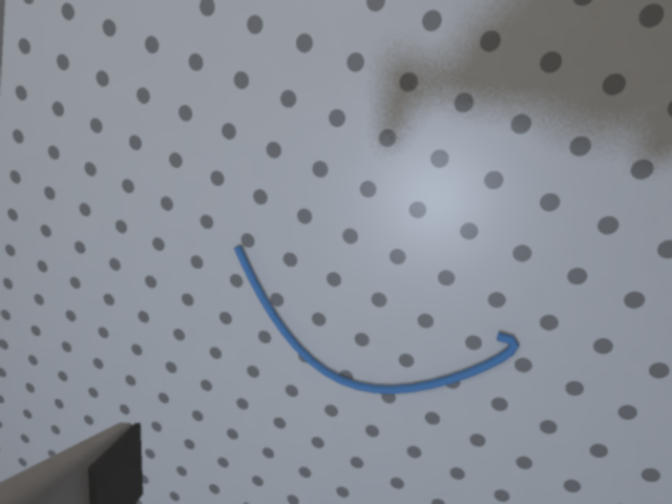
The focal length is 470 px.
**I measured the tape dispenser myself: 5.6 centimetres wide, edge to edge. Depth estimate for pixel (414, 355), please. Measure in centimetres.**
32

